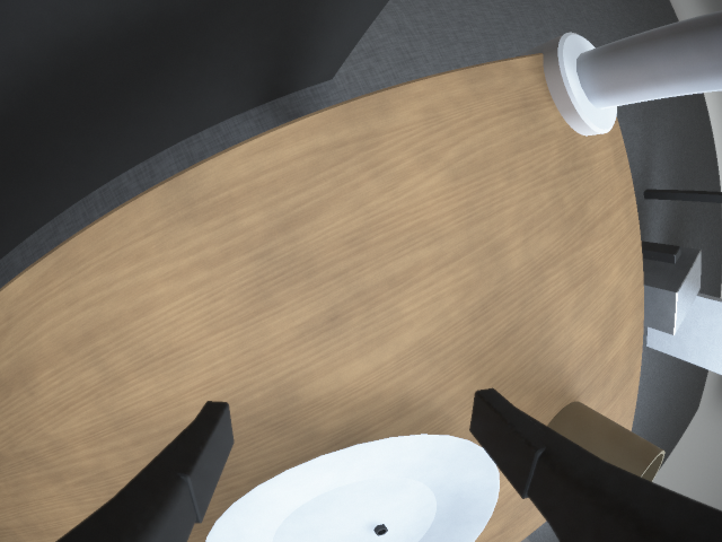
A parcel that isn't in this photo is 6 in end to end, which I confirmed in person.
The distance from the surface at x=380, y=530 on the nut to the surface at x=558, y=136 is 13 in.
